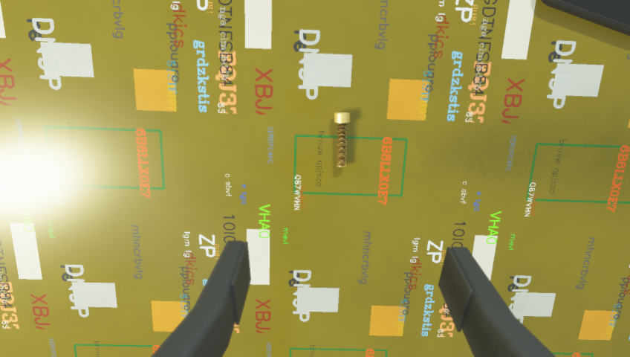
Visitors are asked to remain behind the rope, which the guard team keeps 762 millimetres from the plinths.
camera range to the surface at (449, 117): 208 millimetres.
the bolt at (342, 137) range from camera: 203 millimetres.
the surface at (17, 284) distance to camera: 227 millimetres.
